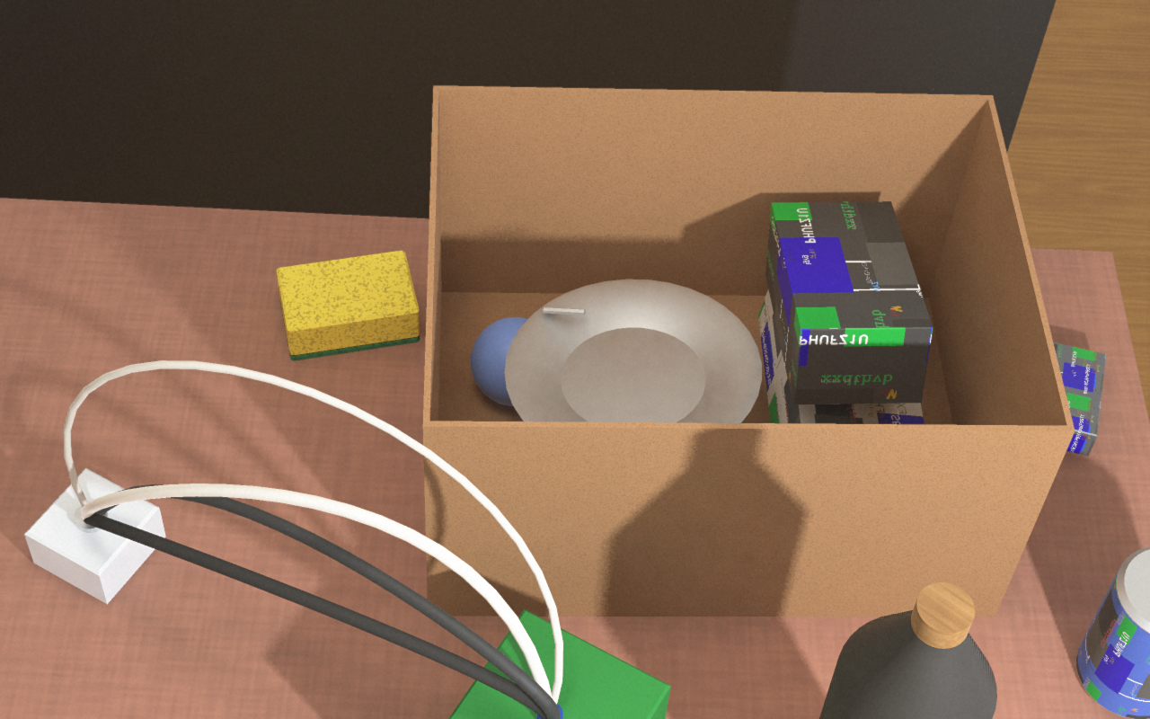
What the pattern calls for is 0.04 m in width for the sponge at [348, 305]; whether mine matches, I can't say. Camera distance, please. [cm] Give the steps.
True span: about 10.2 cm
Endpoints: (282, 314), (415, 294)
Span in pixels = sqrt((415 - 282)^2 + (314 - 294)^2) = 134 px
Focal length: about 1850 px
Distance from the camera = focal length * true span / span in pixels = 1850 * 10.2 / 134 = 140.8 cm
